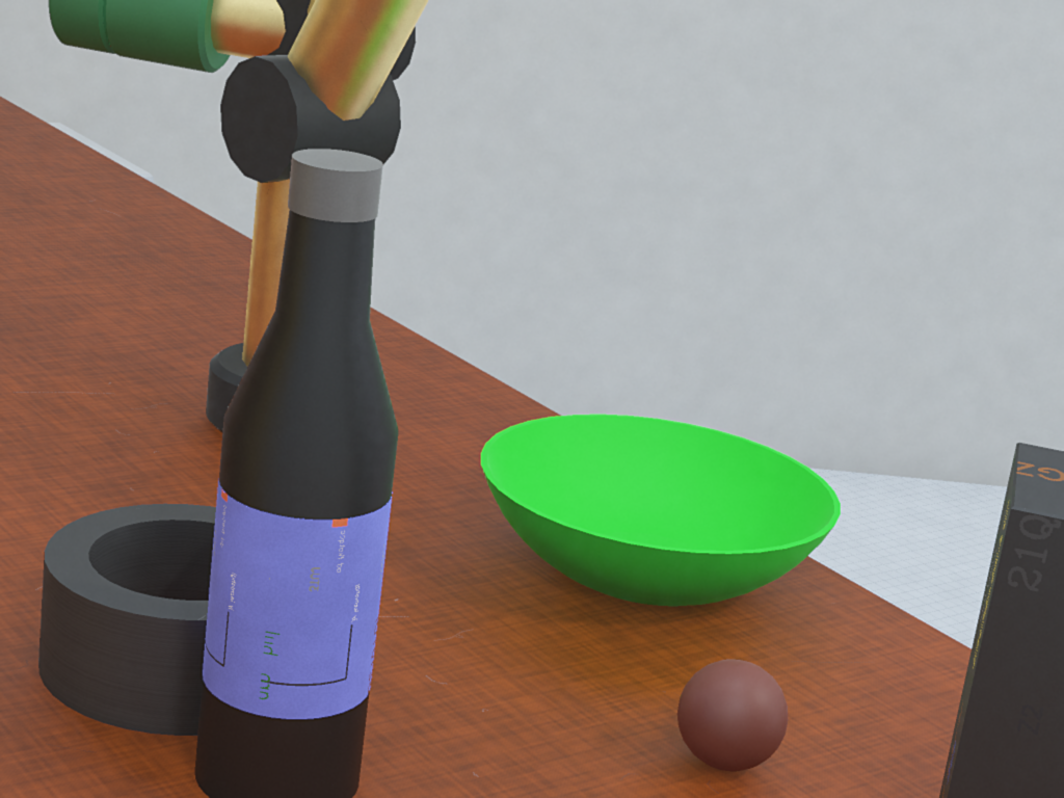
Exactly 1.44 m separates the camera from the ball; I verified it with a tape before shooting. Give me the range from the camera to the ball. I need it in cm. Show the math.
Distance from the camera = 144.0 cm (given)
So the depth is 144.0 cm.
